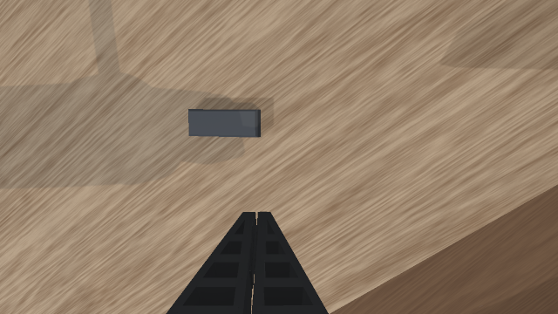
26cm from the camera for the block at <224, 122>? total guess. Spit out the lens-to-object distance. 23.1cm
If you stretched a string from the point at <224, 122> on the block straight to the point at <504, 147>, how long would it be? 18.5cm
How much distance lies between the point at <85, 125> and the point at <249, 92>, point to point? 14.1cm
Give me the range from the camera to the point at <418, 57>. 21.1cm
